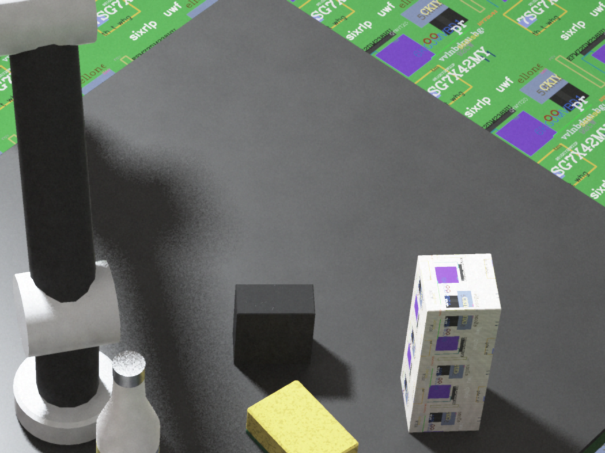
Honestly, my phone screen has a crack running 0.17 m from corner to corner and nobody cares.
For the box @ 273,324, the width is 0.08 m.
